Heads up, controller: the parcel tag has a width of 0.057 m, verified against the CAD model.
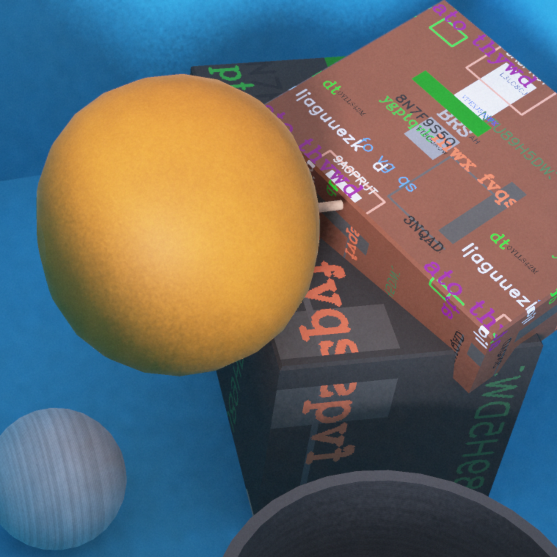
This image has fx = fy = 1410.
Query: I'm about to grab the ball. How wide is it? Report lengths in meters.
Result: 0.039 m
